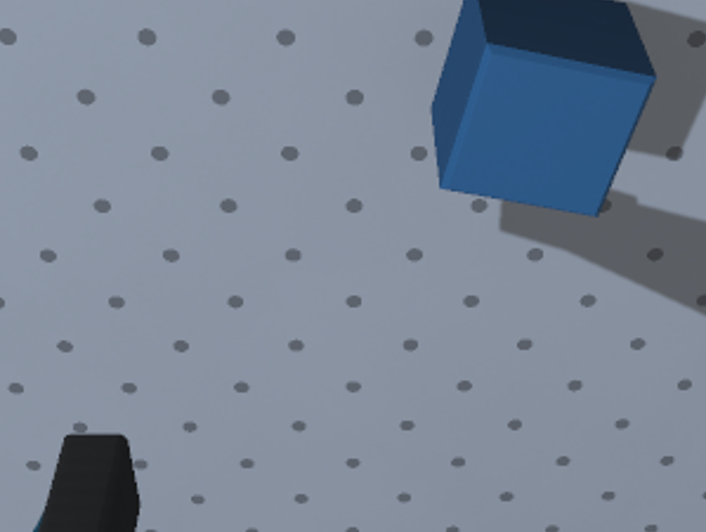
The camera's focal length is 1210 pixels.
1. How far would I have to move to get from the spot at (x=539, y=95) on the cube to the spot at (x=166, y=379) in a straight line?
0.101 meters
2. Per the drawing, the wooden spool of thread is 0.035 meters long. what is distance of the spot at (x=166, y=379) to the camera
0.233 meters
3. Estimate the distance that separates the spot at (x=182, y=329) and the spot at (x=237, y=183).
0.035 meters
